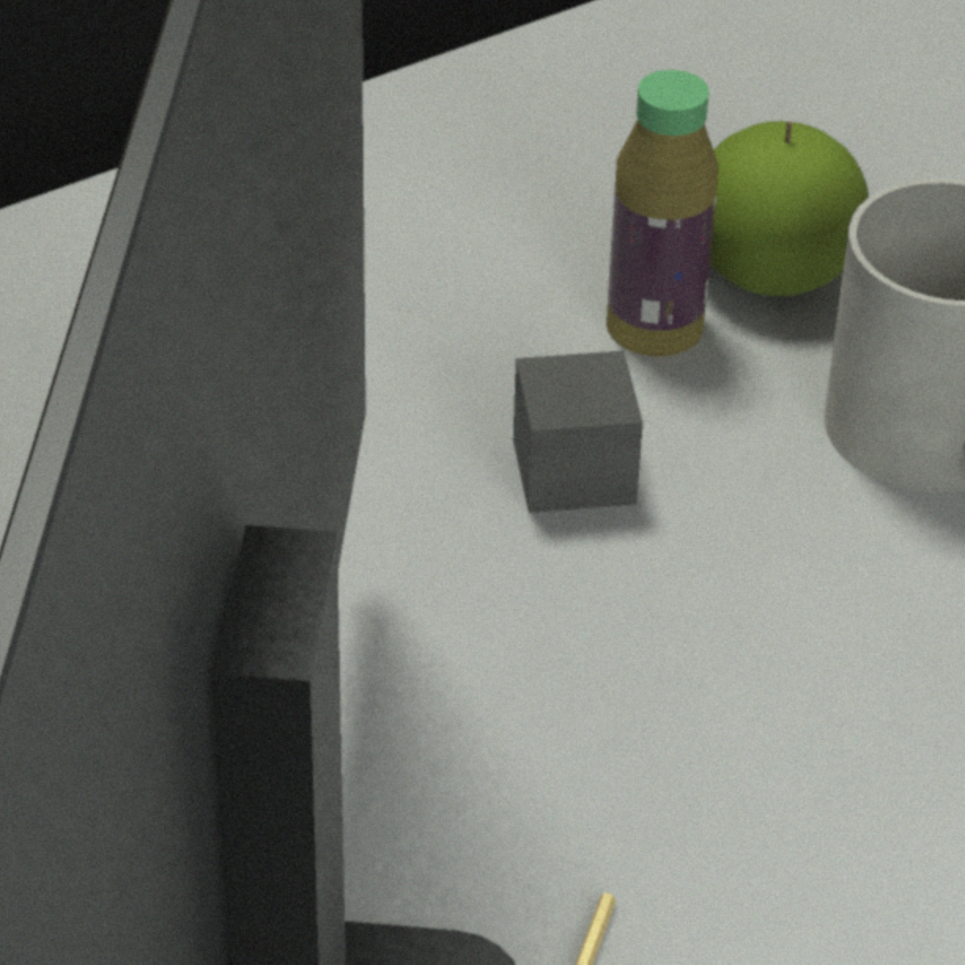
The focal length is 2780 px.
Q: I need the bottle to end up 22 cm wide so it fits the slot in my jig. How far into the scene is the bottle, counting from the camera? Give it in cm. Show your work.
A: Physical span ~ 4.3 cm
Endpoints: (614, 208), (714, 217)
Span in pixels = sqrt((714 - 614)**2 + (217 - 208)**2) = 100 px
Depth = focal length * physical span / span in pixels = 2780 * 4.3 / 100 = 119.5 cm
